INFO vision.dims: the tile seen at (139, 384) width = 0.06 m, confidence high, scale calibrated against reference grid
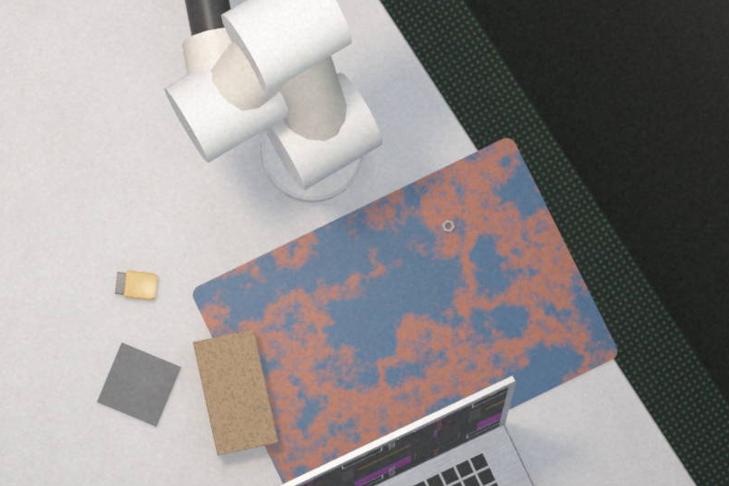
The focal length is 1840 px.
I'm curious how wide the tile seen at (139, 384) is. 0.06 m.
